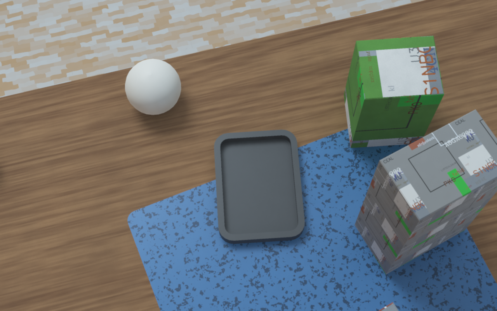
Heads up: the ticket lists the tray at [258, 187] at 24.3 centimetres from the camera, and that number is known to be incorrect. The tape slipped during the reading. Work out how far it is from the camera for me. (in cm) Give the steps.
True span ~ 8.4 cm
Edges: (216, 189), (301, 183)
Span in pixels = sqrt((301 - 216)**2 + (189 - 183)**2) = 85 px
Focal length ~ 810 px
Depth = focal length * true span / span in pixels = 810 * 8.4 / 85 = 80.0 cm
